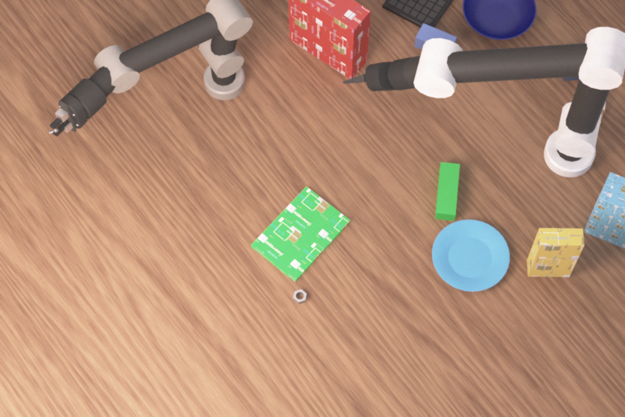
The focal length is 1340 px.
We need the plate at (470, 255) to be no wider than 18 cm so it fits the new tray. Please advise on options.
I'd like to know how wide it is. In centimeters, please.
16 cm
